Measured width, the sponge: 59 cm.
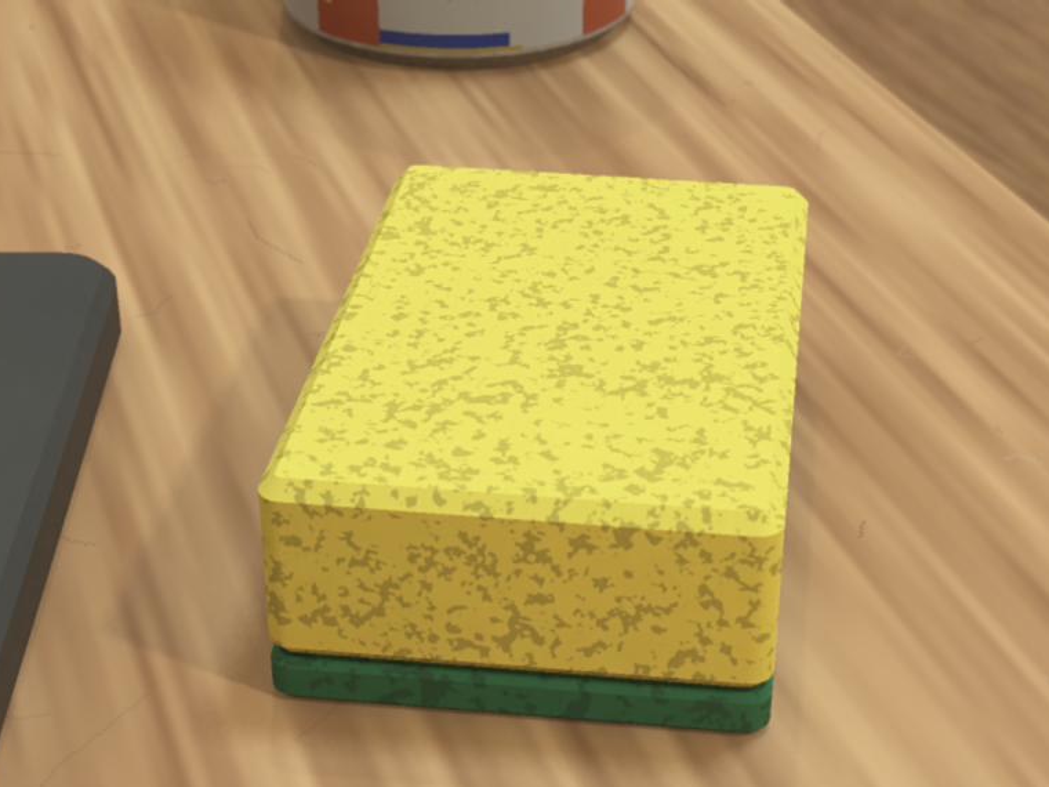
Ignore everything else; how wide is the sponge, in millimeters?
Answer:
Roughly 59 mm. The 59 cm figure must have the wrong number or unit.
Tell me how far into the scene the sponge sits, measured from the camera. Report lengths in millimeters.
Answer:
262 mm.
